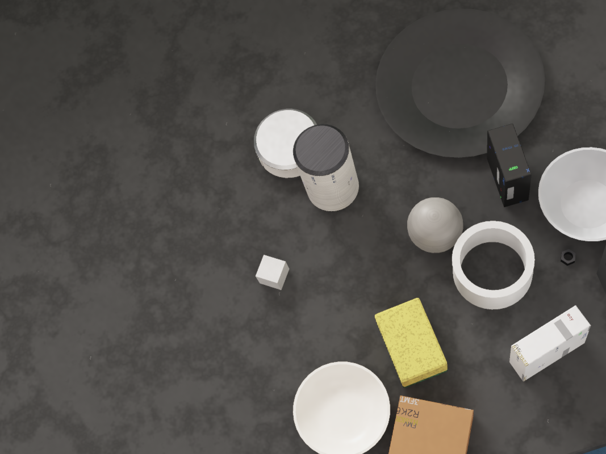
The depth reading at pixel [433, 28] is 1.42 metres.
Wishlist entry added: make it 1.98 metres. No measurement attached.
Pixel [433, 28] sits 1.42 metres from the camera.
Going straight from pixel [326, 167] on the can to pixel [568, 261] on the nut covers 0.31 metres.
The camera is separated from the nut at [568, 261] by 1.29 metres.
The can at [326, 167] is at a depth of 1.25 metres.
